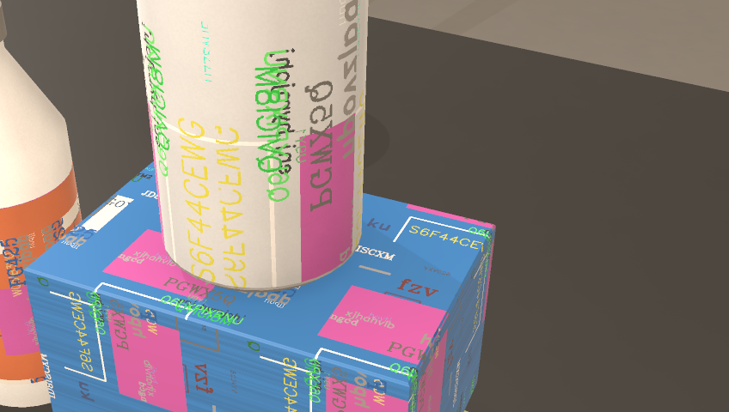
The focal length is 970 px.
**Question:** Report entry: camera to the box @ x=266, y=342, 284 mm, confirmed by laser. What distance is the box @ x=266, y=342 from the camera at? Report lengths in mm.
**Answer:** 284 mm

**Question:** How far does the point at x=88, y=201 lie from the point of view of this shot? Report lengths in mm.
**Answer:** Approximately 625 mm

